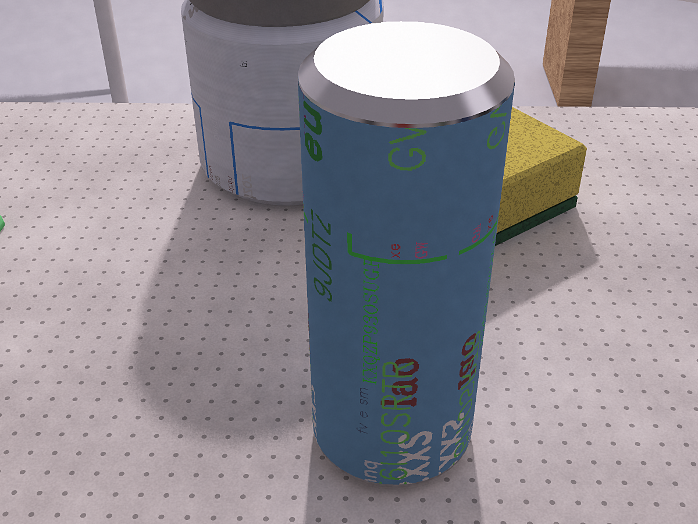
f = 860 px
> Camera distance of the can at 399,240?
About 8.2 inches
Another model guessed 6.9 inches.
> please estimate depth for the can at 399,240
About 8.2 inches
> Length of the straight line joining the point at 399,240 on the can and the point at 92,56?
About 79.6 inches
